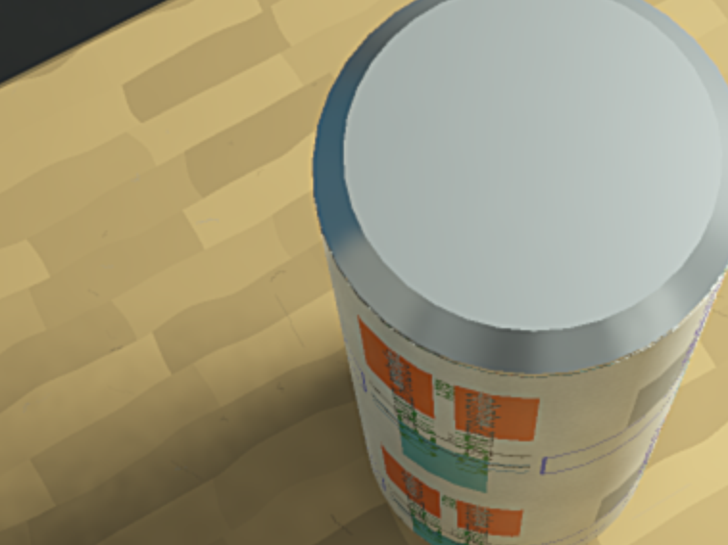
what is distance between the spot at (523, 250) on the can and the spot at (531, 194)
Roughly 0.007 metres

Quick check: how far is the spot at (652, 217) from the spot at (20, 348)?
Roughly 0.173 metres

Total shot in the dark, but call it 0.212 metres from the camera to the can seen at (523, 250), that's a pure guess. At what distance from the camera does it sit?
Roughly 0.204 metres

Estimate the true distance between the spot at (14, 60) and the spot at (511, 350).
Roughly 0.993 metres

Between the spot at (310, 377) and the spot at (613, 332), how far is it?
Roughly 0.144 metres

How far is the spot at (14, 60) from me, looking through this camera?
Roughly 1.154 metres

